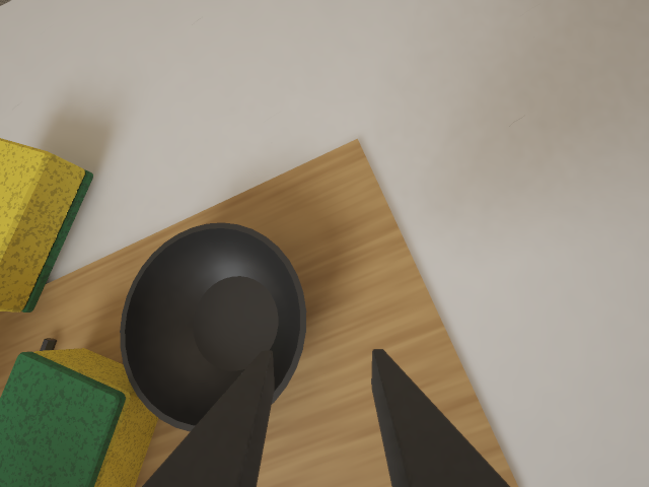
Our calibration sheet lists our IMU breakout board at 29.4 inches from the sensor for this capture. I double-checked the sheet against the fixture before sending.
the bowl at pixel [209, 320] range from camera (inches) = 8.2
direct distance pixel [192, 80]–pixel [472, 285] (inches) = 9
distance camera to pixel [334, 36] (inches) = 9.4
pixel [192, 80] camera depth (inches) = 10.2
